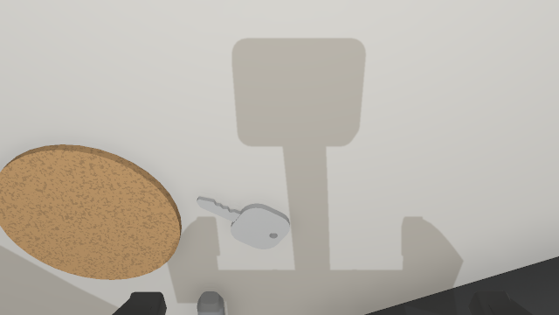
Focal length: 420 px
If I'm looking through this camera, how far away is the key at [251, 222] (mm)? 198mm
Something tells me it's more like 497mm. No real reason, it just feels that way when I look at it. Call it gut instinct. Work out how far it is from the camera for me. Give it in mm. 198mm
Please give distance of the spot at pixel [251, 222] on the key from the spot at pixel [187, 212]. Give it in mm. 31mm
